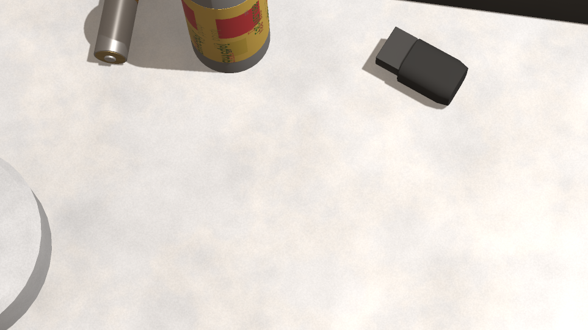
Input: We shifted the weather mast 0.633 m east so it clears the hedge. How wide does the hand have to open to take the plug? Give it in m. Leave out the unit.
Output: 0.026
